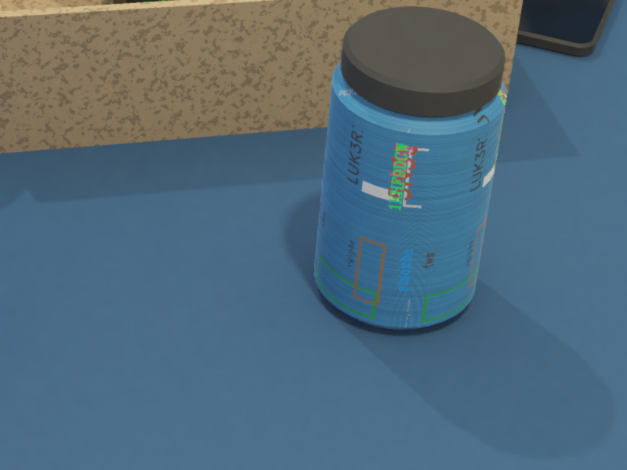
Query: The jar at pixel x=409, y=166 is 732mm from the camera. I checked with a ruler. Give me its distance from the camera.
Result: 732mm
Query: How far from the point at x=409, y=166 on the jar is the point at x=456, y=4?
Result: 183mm
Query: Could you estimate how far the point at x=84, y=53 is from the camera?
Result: 854mm
